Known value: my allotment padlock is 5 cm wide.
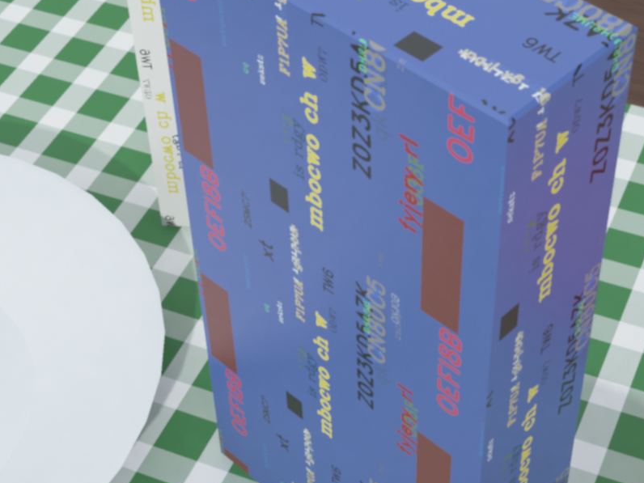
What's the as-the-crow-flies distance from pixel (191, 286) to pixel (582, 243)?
19.5 cm
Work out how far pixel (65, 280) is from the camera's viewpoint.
44.6 cm
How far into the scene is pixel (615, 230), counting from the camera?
47.1 cm
